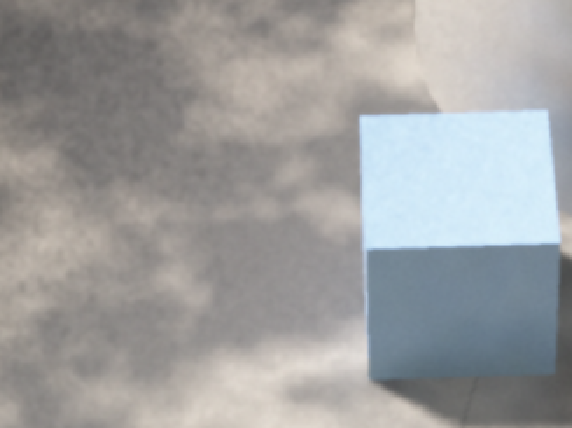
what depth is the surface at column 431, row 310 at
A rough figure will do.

About 42 cm.

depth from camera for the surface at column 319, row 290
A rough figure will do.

About 44 cm.

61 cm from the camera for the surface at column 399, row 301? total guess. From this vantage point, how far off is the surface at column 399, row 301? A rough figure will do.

About 42 cm.

